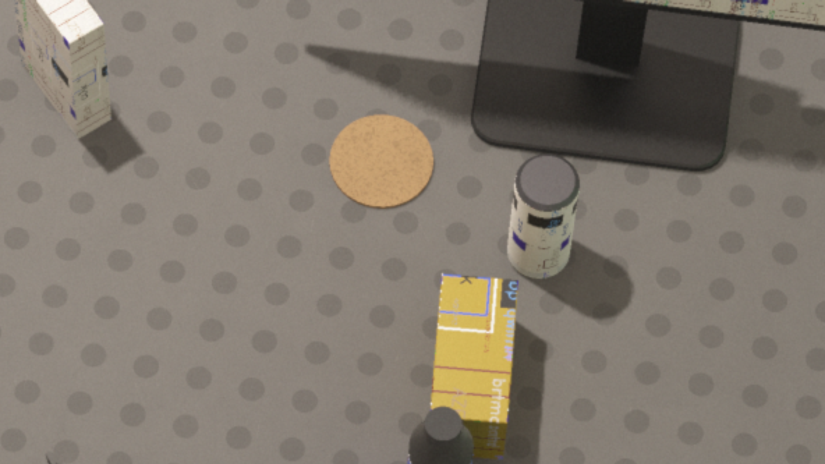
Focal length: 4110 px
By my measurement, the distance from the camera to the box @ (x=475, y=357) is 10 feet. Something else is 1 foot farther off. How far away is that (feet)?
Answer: 11 feet.
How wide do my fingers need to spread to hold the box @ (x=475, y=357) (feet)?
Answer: 0.2 feet.
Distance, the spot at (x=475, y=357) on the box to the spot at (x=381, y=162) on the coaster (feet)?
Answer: 0.7 feet.
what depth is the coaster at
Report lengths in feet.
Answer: 10.5 feet.
